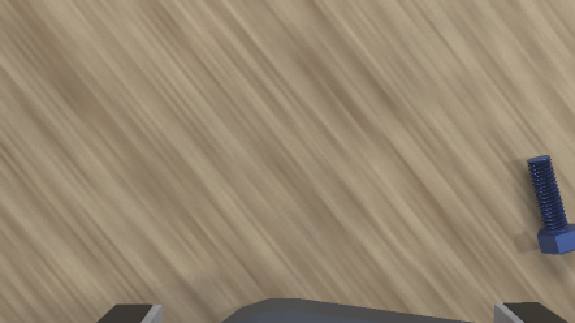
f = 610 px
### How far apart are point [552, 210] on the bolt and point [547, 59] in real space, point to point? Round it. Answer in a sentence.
In the real scene, point [552, 210] on the bolt and point [547, 59] are separated by 6 cm, point to point.

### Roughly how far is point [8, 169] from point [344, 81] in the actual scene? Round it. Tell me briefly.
Going straight from point [8, 169] to point [344, 81] covers 15 cm.

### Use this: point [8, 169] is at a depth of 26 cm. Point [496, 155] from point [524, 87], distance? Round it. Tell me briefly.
From point [496, 155] to point [524, 87] it is 3 cm.

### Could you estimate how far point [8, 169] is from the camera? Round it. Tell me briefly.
The camera is separated from point [8, 169] by 26 cm.

